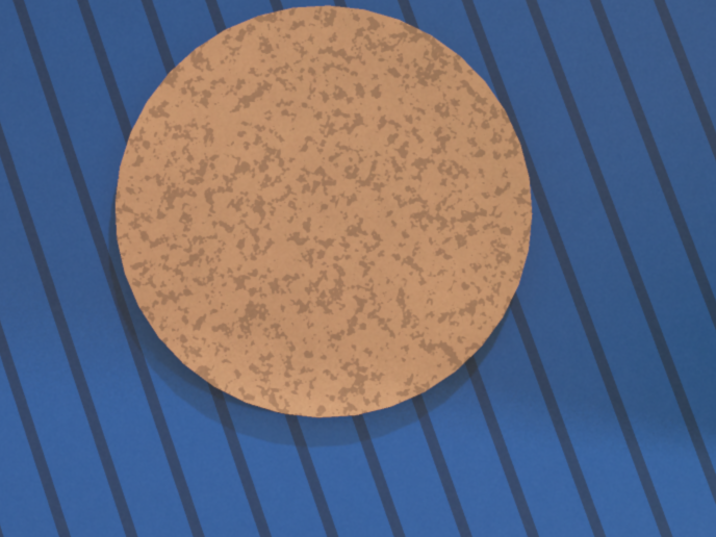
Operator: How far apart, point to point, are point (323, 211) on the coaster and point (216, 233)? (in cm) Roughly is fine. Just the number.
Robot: 2
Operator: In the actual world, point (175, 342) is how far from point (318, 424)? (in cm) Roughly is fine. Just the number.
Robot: 3
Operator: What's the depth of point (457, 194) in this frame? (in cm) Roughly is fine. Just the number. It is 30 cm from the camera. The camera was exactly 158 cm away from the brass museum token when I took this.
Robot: 30
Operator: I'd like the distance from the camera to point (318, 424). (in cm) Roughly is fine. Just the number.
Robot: 30
